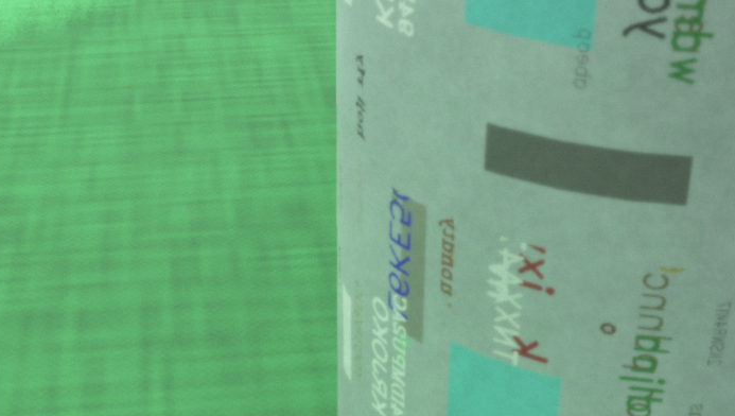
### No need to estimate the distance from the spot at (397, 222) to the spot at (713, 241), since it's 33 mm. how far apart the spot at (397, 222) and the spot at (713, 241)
Using the given value, 33 mm.

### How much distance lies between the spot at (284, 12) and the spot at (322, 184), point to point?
101 mm

